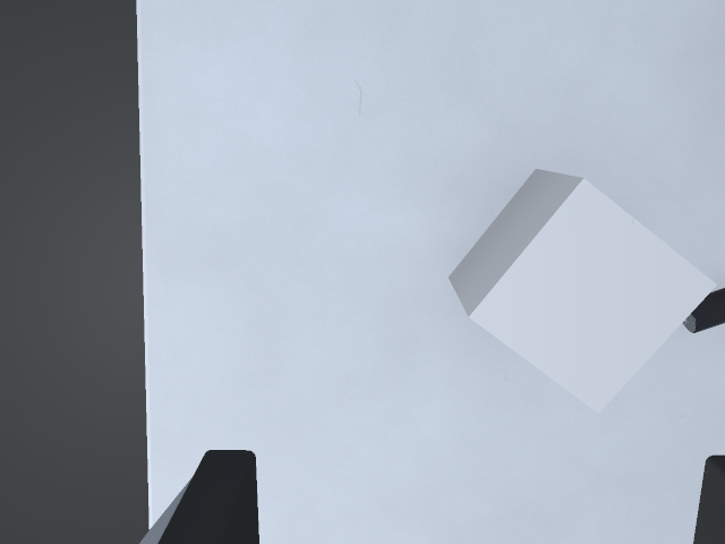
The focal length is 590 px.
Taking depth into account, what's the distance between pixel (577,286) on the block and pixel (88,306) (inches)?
44.9
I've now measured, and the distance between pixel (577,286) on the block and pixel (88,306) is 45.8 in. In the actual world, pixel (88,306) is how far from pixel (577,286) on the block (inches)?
45.8
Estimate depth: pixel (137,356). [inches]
46.1
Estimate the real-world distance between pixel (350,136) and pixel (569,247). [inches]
3.1
